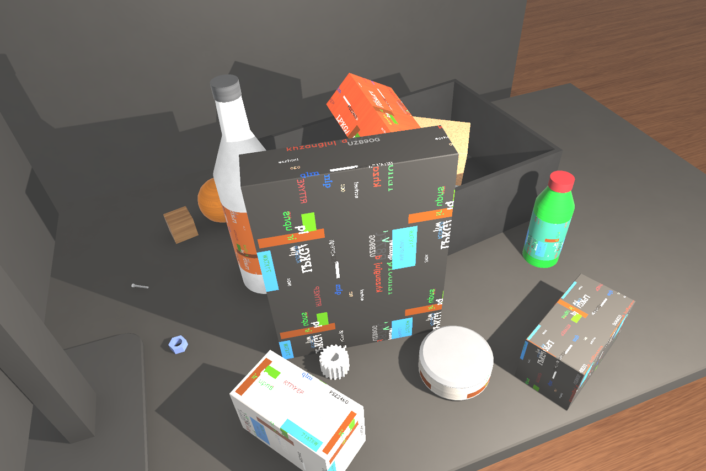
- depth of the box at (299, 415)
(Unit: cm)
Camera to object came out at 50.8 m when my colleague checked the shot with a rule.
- It looks closer to 50.8 cm, so I'd double-check that 50.8 m.
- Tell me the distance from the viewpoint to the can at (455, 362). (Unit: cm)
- About 59 cm
